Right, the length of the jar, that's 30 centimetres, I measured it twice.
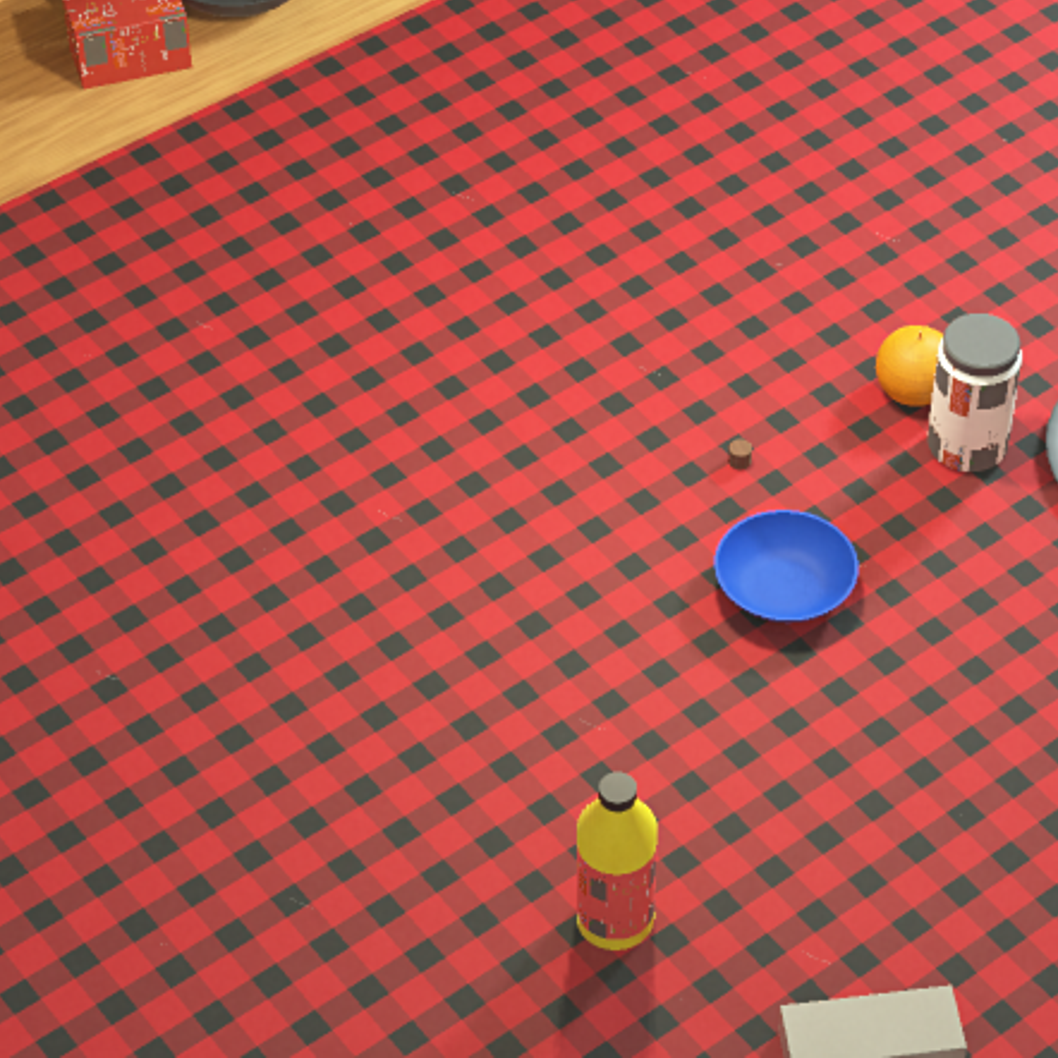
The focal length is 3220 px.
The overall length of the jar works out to 30 centimetres.
